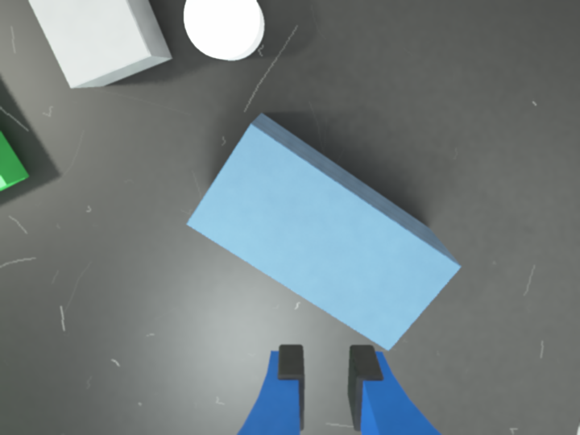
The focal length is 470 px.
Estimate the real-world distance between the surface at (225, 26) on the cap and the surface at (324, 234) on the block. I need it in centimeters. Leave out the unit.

11.3

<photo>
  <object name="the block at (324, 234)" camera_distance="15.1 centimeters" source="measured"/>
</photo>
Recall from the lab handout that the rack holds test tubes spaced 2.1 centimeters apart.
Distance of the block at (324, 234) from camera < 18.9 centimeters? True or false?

true

